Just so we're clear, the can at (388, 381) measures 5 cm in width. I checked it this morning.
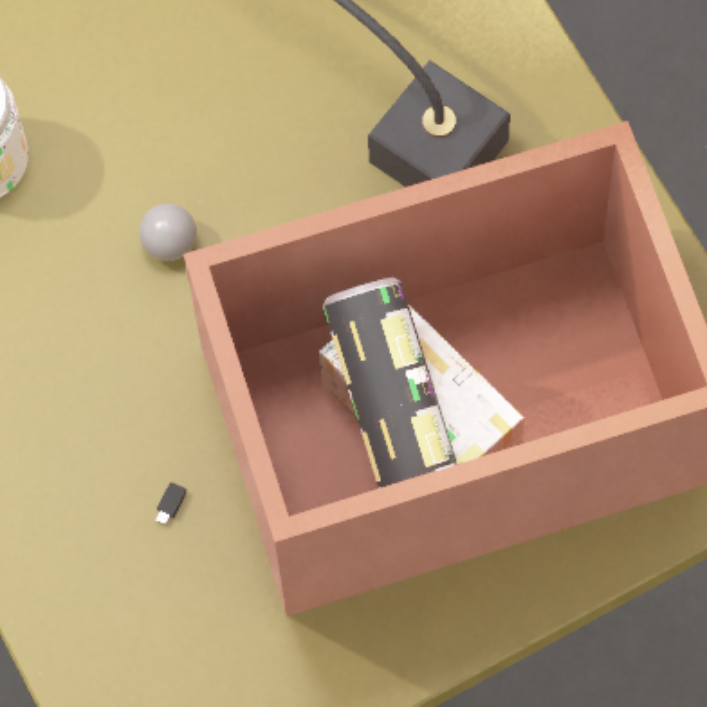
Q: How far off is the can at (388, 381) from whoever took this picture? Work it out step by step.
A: Physical size = 5.0 cm (given)
Edges: (351, 392), (428, 368)
Size in the image = √((428 - 351)² + (392 - 368)²) = 81 px
Focal length ≈ 3170 px
Depth = focal length · physical size / size in the image = 3170 · 5.0 / 81 = 195.7 cm
